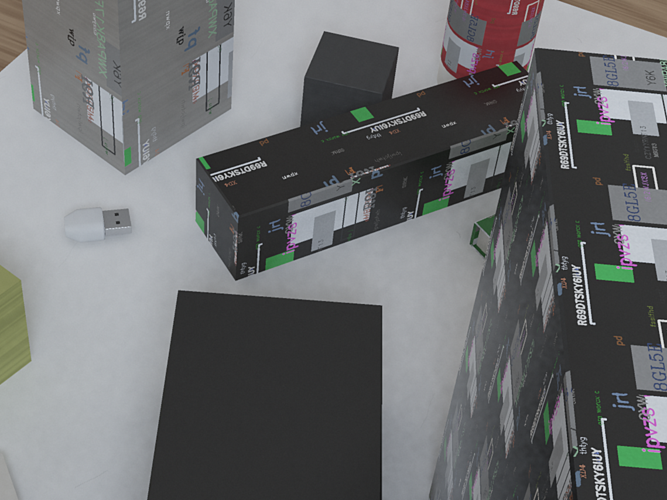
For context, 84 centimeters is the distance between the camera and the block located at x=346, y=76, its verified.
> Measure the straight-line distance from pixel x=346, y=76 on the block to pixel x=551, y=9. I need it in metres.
I get 0.233 meters.
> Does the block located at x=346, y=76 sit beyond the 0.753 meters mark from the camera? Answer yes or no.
Yes.
